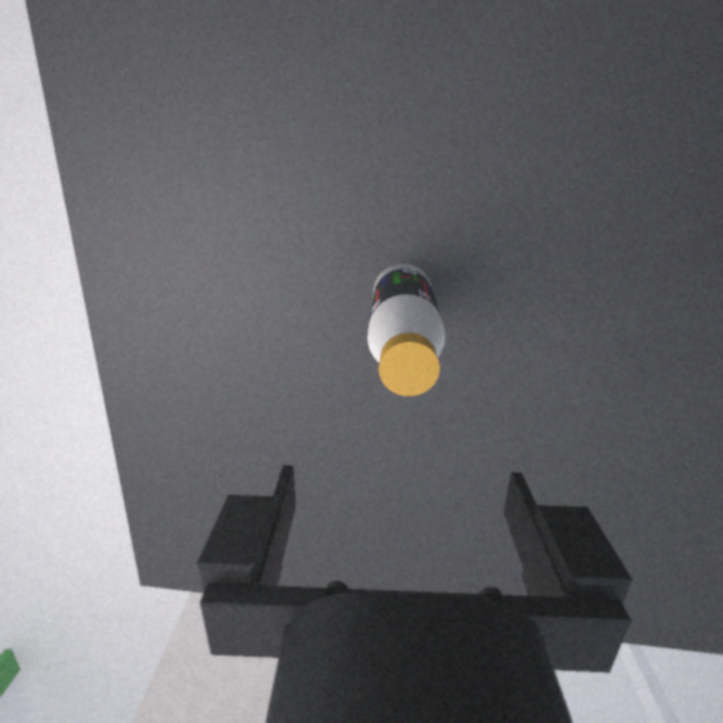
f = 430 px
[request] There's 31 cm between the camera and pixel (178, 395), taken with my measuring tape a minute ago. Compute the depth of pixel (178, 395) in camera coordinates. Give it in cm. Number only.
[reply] 31
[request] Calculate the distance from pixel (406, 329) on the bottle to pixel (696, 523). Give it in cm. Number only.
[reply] 31.7
